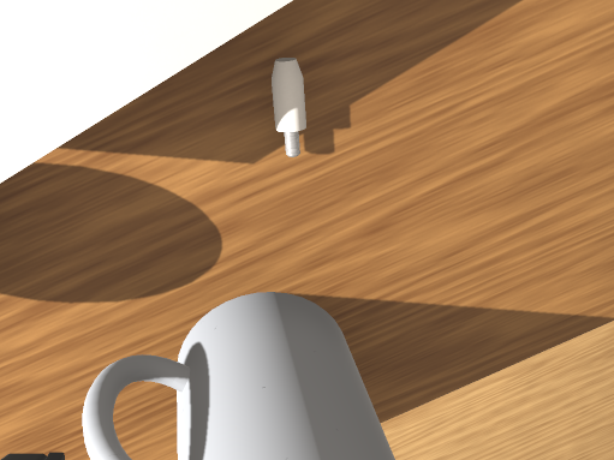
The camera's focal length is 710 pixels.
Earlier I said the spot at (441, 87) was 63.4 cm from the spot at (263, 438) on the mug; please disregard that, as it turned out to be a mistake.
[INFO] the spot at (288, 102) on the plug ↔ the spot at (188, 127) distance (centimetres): 4
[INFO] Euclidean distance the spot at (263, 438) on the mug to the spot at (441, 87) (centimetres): 15
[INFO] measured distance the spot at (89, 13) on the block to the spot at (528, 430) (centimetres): 133.4
